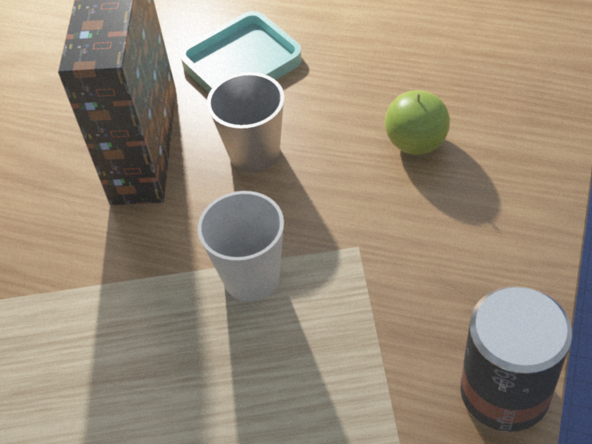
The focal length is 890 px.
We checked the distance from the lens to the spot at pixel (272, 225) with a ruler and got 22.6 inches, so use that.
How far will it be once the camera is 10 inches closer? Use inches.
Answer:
12.6 inches
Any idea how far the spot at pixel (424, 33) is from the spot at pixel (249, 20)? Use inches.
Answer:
5.7 inches
